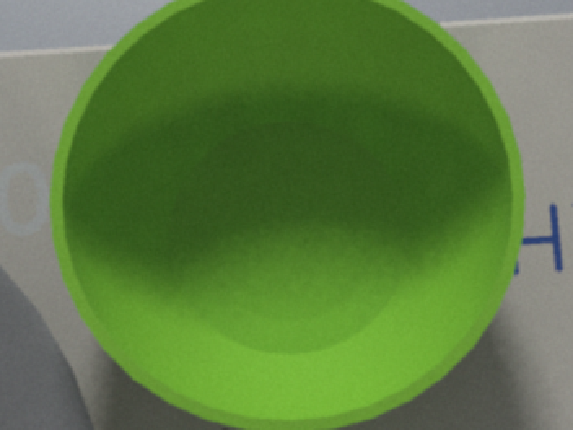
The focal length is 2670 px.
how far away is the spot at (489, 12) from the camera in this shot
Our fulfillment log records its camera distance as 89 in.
89 in, going by the figure you gave.
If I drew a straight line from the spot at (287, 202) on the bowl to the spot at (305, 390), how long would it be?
I get 3 in.
